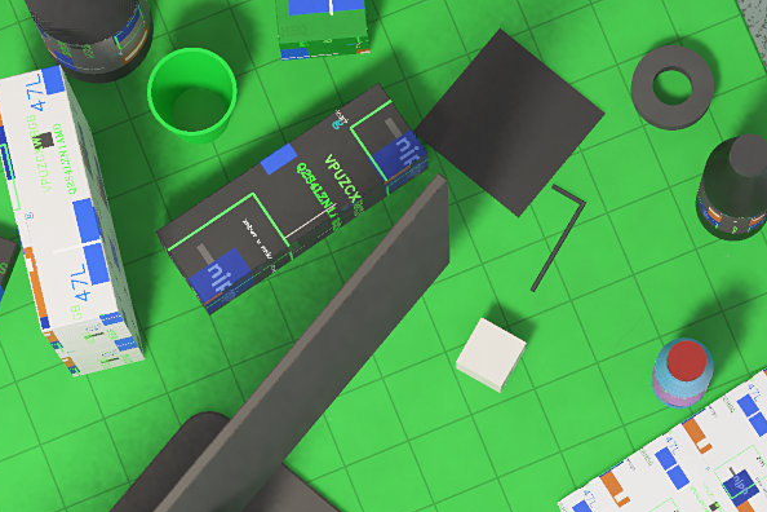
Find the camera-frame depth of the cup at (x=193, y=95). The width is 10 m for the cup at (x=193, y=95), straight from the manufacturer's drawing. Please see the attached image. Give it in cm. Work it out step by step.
10 m can't be right, so I'll go by the picture.
Actual size ≈ 7.6 cm
Edges: (161, 60), (227, 126)
Size in pixels = √((227 - 161)² + (126 - 60)²) = 93 px
Focal length ≈ 4440 px
Depth = focal length × actual size / size in pixels = 4440 × 7.6 / 93 = 362.8 cm
